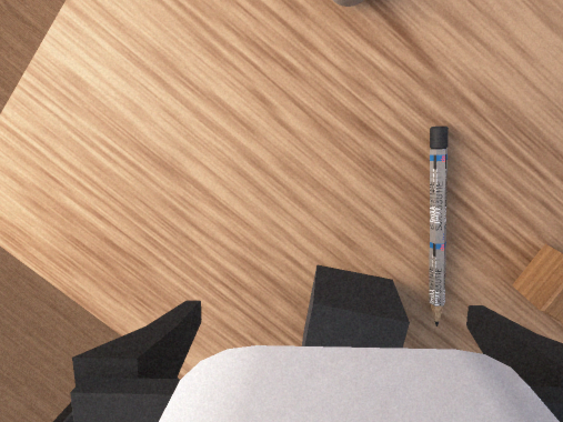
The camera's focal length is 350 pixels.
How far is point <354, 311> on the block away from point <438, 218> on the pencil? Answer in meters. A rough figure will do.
~0.08m.
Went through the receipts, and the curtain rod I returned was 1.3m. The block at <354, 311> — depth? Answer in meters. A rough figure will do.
~0.19m.
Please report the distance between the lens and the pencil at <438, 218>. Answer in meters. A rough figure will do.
~0.21m.
